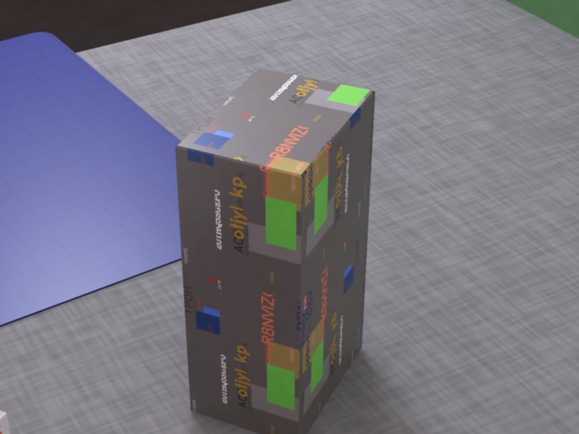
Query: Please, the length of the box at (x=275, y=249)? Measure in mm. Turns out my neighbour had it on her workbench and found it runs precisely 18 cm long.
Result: It's 180 mm long.
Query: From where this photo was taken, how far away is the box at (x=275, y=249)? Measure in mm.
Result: The camera is 515 mm from the box at (x=275, y=249).
